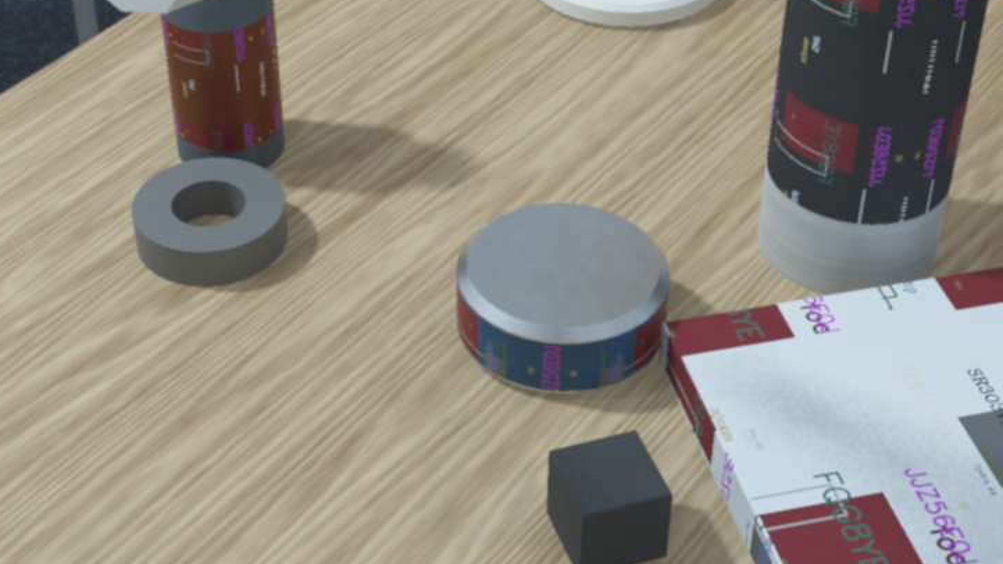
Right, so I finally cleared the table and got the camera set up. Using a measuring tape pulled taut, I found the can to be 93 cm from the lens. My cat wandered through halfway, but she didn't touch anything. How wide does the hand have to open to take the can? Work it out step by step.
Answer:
Distance from the camera = 93.0 cm, as given
Edges: (457, 297), (667, 297)
Apparent size = 667 - 457 = 210 px
Focal length ~ 1840 px
True size = distance from the camera * apparent size / focal length = 93.0 * 210 / 1840 = 10.6 cm
